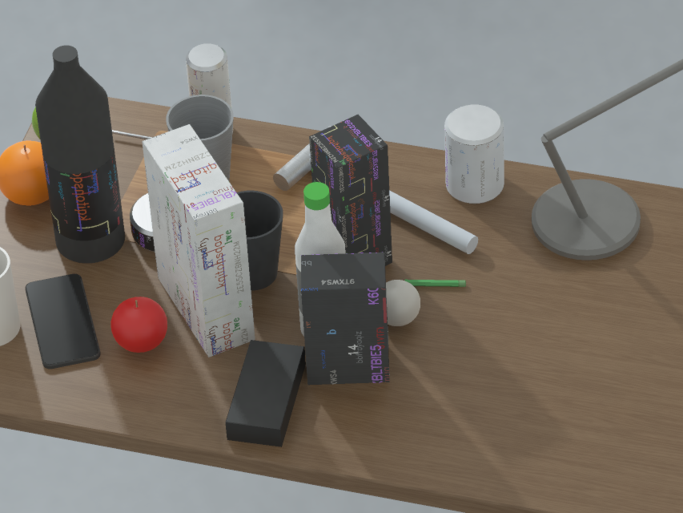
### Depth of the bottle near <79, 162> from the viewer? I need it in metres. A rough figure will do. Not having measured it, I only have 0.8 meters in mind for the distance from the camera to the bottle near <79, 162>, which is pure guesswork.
Around 3.8 meters

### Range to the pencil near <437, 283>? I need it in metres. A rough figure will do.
Around 3.8 meters

